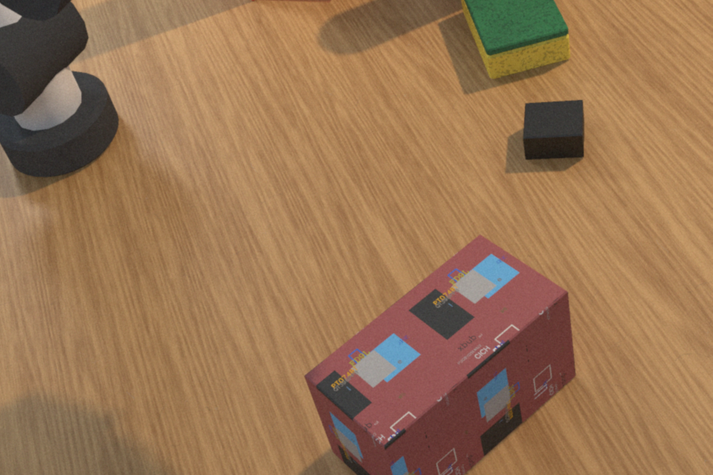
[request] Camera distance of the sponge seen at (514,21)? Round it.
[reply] around 82 cm
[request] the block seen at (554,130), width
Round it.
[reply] around 4 cm
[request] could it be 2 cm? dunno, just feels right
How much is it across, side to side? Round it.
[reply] around 4 cm
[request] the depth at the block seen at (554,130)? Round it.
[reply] around 75 cm
